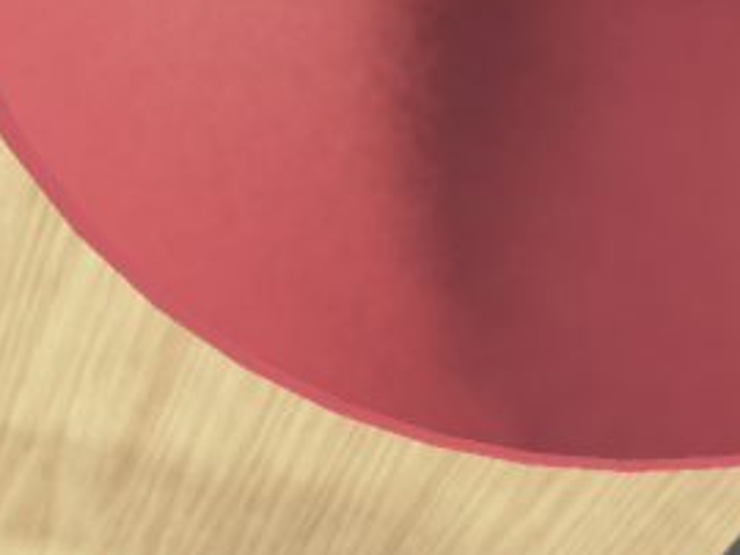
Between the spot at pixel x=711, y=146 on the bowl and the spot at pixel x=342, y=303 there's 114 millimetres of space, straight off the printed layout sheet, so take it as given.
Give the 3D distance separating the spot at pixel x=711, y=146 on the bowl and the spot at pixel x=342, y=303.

114 millimetres

